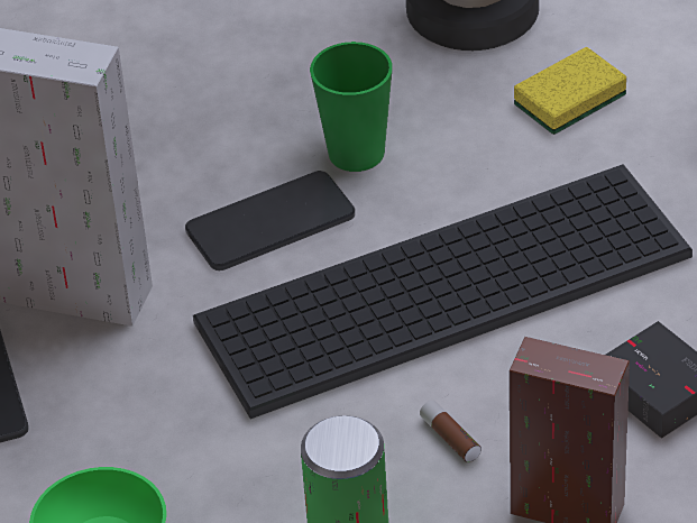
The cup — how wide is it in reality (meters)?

It measures about 0.07 meters.

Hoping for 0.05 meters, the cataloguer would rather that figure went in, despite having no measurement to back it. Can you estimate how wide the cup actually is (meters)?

It measures about 0.07 meters.

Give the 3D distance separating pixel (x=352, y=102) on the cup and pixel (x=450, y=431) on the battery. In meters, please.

Close to 0.36 meters.

